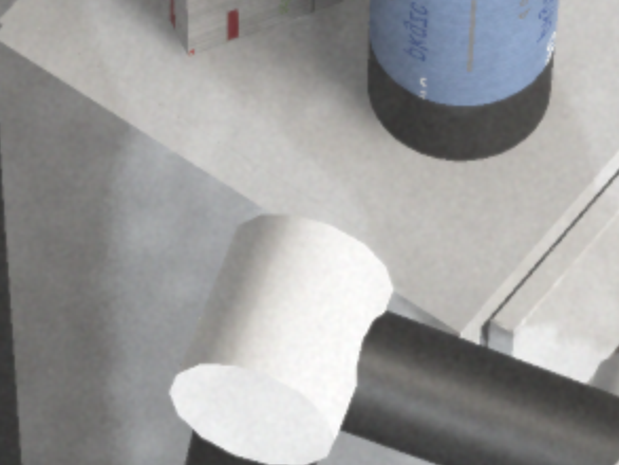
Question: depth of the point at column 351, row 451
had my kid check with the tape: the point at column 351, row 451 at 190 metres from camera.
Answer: I think there's been a mix-up: it looks like 2.29 metres, not 190 metres.

